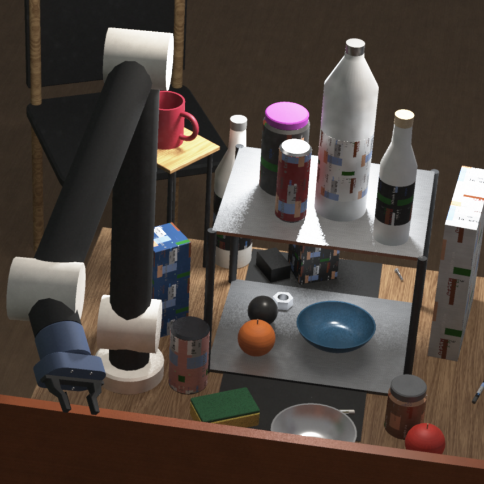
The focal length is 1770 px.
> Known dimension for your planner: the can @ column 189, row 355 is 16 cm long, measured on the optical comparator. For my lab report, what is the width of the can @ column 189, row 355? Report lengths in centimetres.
8 cm
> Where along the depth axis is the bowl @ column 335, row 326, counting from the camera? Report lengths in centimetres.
381 cm
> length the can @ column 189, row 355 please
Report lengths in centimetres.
16 cm
